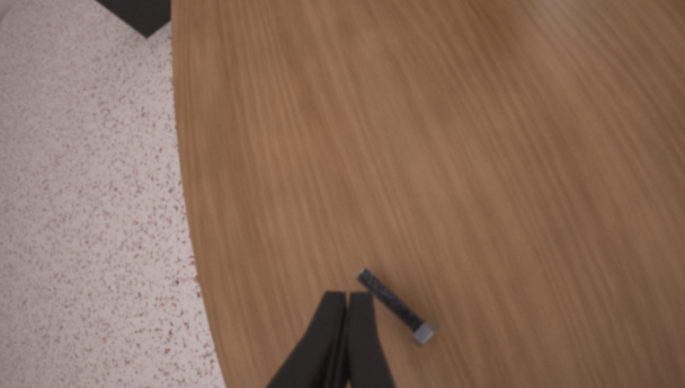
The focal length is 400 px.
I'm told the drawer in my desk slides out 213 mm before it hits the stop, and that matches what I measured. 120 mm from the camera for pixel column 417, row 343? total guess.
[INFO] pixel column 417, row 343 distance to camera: 124 mm
